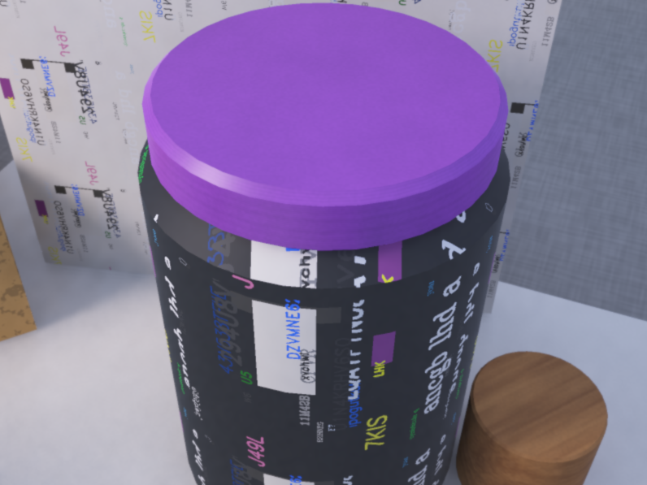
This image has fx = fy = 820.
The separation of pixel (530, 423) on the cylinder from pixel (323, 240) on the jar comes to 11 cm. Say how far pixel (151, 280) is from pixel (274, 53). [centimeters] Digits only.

15.9

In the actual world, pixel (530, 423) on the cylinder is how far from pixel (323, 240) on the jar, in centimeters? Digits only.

11

